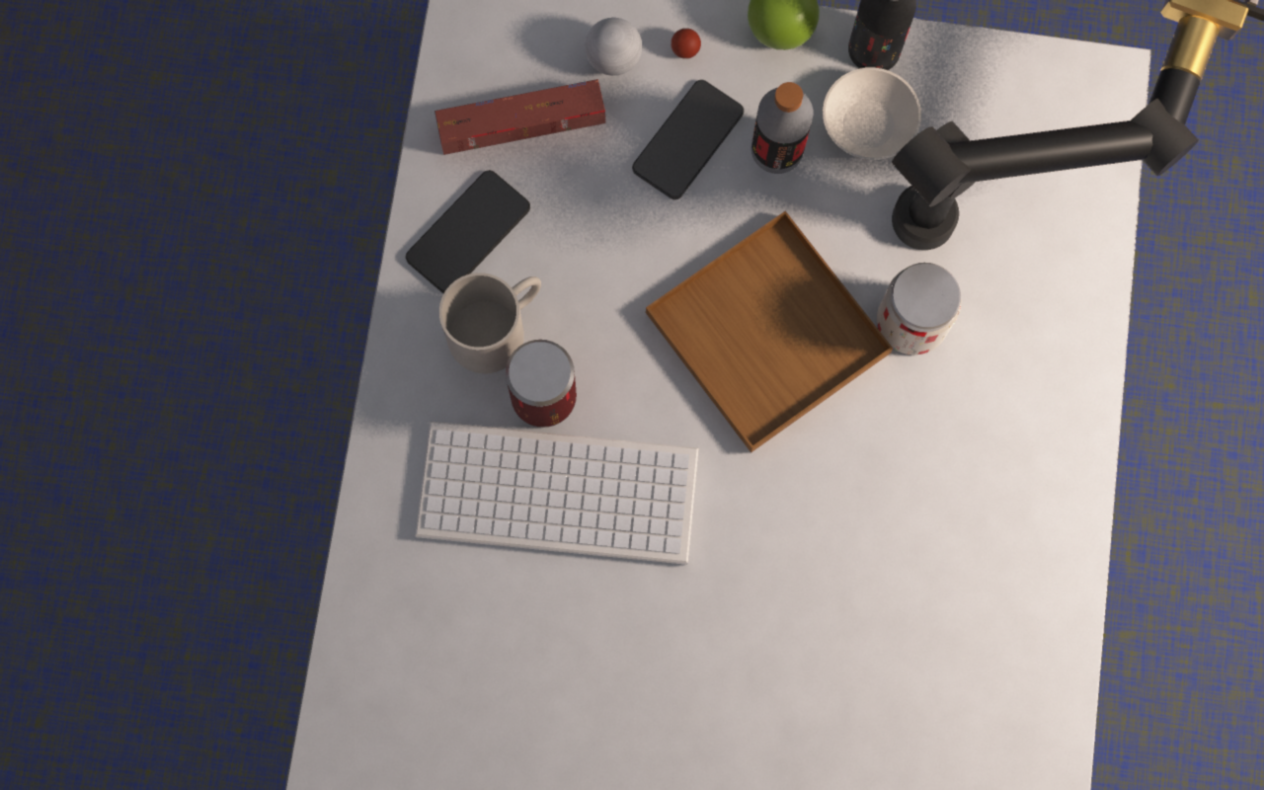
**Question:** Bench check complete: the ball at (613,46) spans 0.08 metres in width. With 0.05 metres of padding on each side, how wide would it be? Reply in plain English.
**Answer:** That comes to 0.18 metres.

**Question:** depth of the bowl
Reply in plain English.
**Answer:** 2.75 metres.

